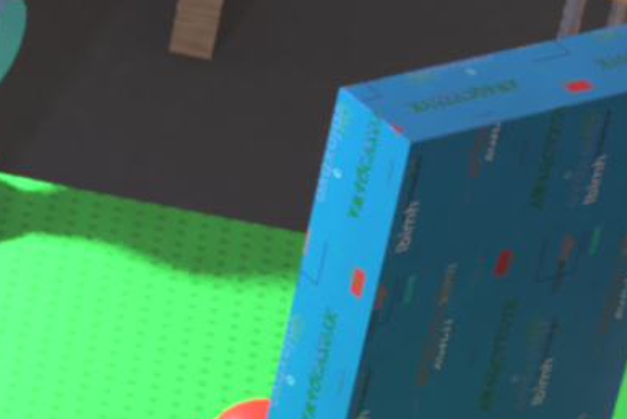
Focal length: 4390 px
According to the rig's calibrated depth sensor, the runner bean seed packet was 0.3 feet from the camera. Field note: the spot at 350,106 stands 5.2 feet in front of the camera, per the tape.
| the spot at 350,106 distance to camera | 5.2 feet |
